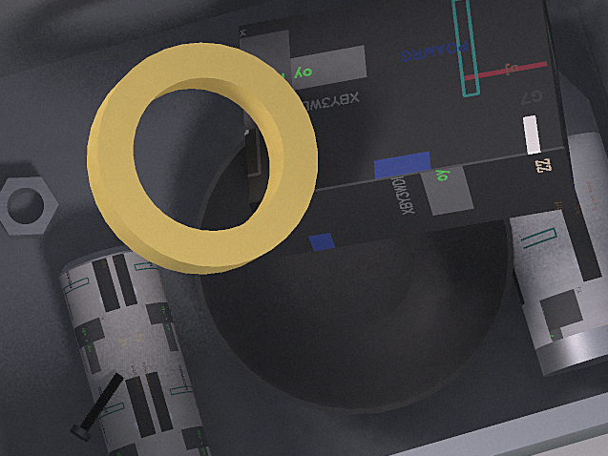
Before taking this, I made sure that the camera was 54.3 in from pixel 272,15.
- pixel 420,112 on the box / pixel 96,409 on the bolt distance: 9.3 in.
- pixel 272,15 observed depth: 54.3 in.
